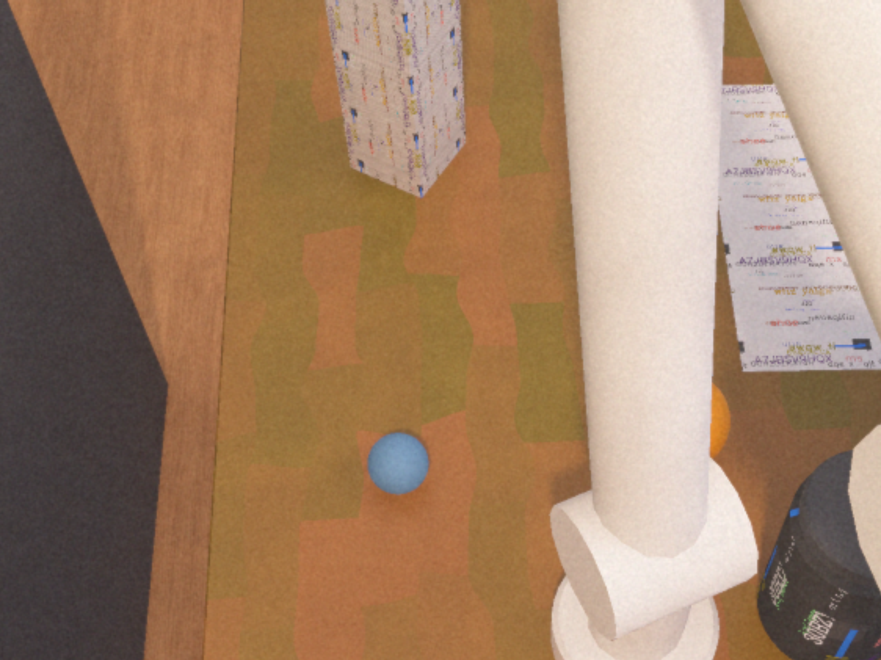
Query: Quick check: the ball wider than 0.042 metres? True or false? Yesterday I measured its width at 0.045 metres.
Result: True
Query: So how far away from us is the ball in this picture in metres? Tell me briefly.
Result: It's 0.947 metres away.
